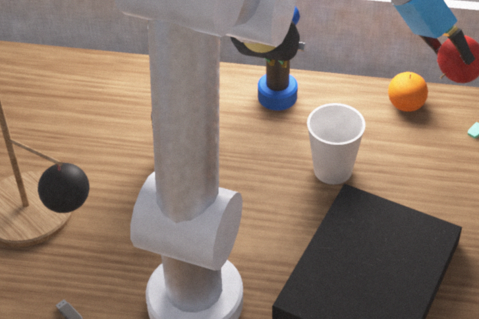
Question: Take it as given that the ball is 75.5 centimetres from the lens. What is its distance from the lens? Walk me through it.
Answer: Distance from the camera = 75.5 cm (as stated)
There's nothing to calculate: the depth is 75.5 cm.
